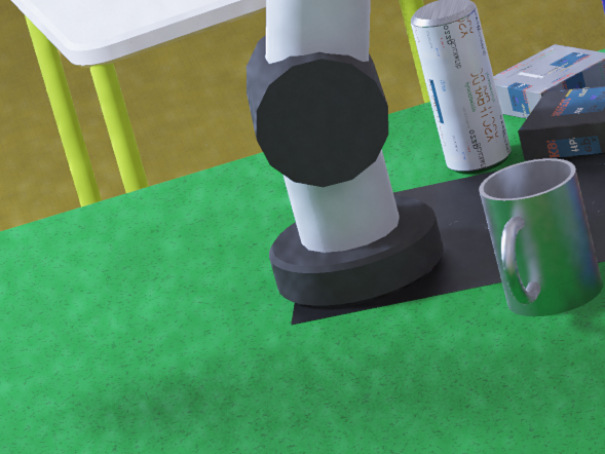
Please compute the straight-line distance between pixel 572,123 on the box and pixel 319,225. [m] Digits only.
0.26
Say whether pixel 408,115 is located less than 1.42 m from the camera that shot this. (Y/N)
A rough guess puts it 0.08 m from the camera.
N
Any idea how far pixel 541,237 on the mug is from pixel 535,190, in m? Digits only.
0.07
